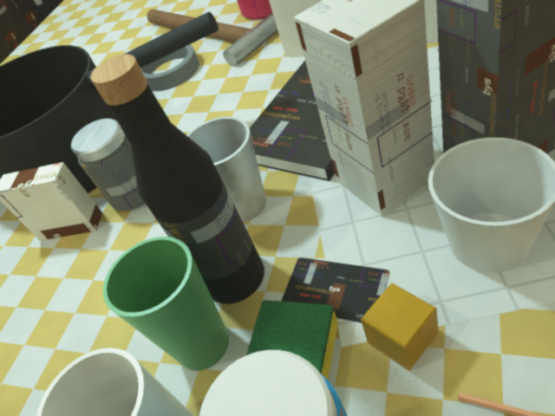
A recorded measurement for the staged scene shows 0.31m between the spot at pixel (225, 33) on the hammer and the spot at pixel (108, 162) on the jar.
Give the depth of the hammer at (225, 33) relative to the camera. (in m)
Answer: 0.692m
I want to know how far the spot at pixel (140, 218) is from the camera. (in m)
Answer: 0.507m
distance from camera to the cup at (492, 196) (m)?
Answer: 0.383m
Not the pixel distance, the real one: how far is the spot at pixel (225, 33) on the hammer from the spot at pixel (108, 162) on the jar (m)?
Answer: 0.31m
